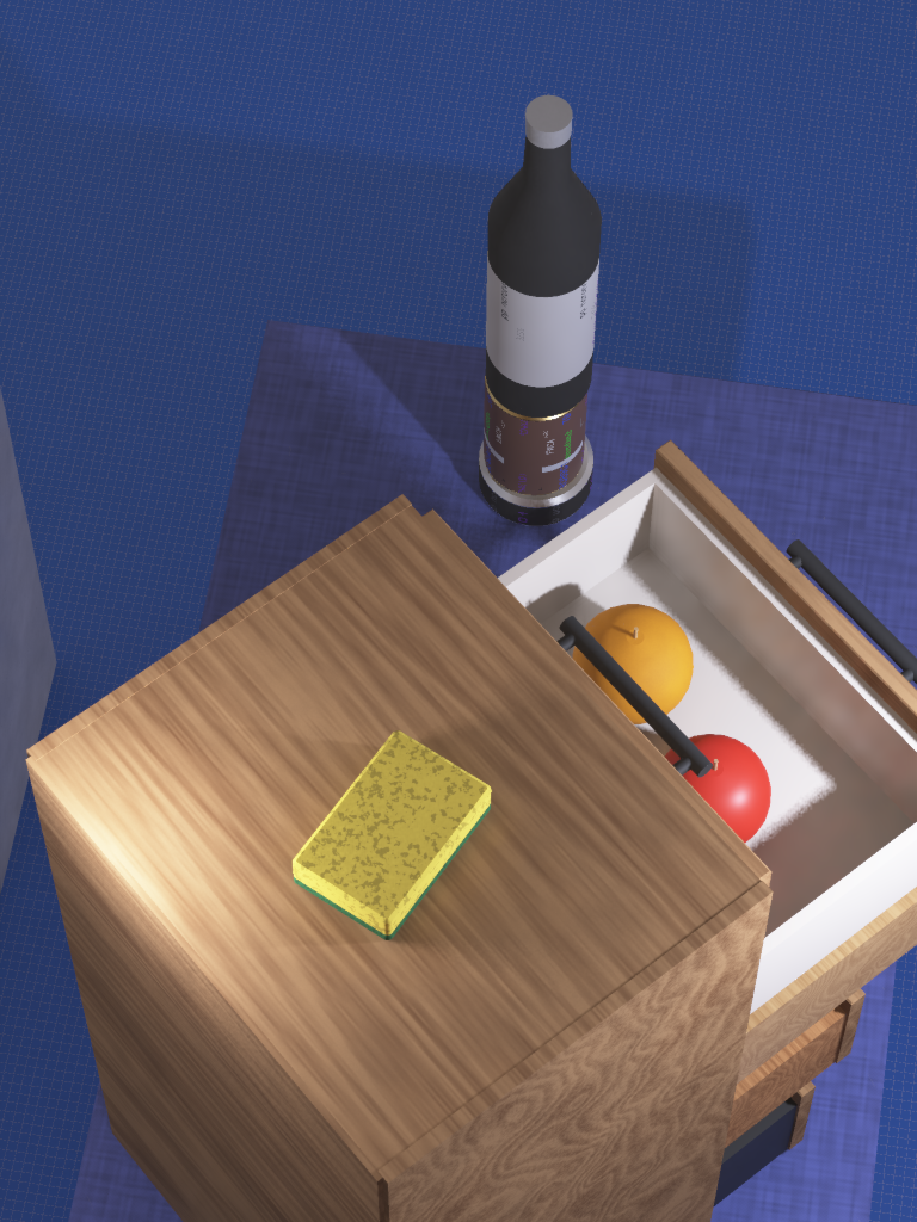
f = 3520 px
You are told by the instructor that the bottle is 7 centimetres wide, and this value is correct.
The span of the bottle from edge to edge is 7 centimetres.
